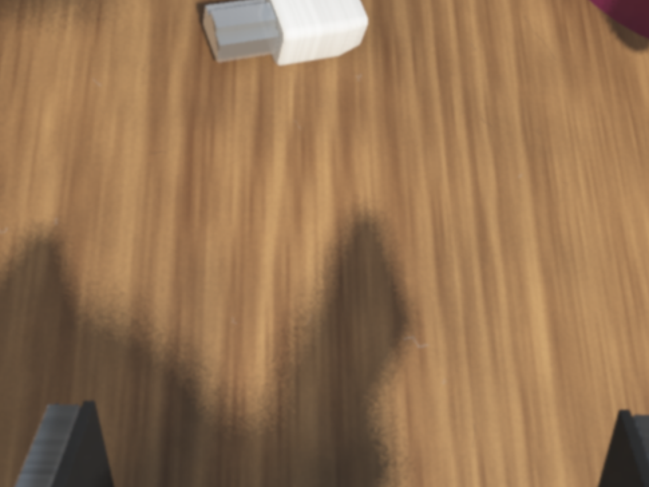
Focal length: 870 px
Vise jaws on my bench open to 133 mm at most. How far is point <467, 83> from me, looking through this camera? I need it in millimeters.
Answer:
226 mm
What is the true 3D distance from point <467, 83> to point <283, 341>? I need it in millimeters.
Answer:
88 mm
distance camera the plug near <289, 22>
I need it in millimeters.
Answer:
205 mm
